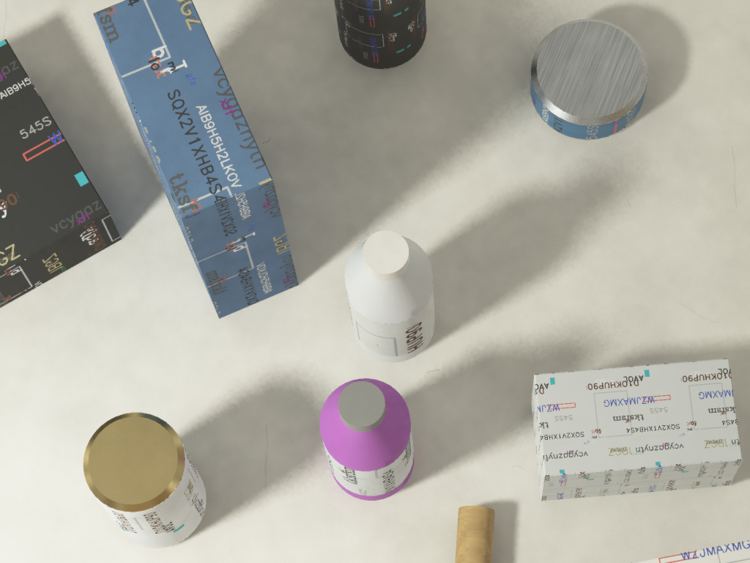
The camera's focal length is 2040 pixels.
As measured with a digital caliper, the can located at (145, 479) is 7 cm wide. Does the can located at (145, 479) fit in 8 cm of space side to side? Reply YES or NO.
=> YES
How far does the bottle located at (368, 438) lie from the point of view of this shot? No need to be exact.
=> 145 cm
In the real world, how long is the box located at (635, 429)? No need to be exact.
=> 15 cm
